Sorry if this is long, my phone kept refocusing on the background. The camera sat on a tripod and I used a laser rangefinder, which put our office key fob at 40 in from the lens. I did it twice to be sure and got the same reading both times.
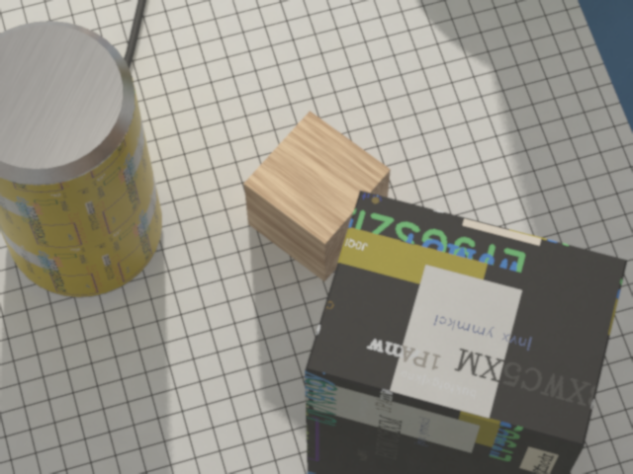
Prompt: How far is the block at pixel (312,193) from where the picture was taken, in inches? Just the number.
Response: 26.5

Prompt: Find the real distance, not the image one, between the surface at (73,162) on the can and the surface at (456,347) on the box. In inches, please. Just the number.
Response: 6.2

